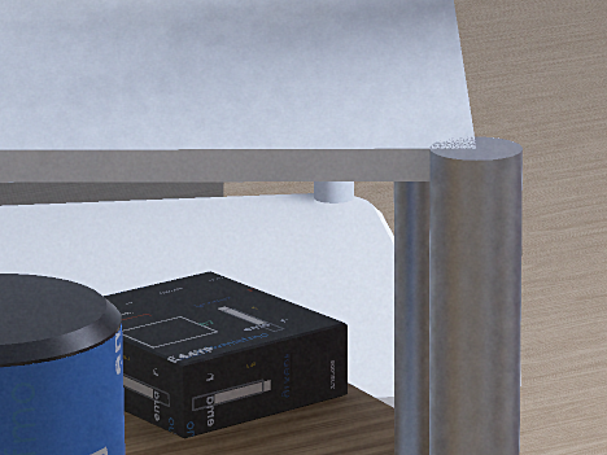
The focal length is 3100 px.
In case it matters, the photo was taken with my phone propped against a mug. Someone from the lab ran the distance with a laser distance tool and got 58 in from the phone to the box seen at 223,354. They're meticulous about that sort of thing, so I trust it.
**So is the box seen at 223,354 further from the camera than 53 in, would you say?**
yes

